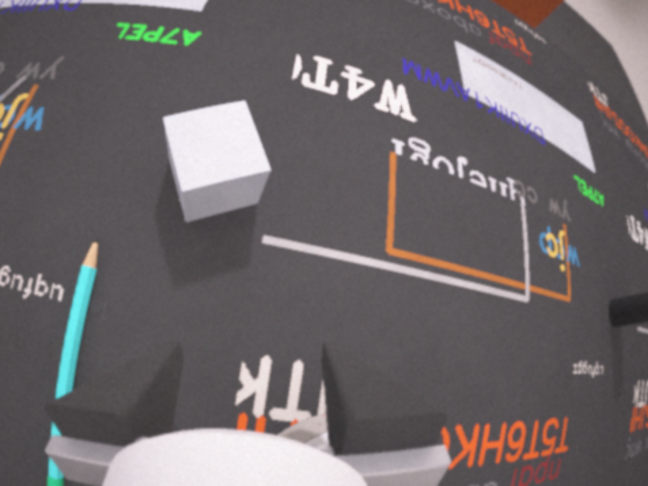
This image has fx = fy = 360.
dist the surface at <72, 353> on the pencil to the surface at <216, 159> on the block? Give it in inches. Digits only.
4
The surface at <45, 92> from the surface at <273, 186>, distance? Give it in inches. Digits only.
5.8
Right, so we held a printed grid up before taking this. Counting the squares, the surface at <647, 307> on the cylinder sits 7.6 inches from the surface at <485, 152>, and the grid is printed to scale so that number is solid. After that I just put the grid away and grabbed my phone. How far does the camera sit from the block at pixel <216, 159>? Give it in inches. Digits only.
5.2
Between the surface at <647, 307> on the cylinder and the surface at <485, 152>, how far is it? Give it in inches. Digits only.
7.6
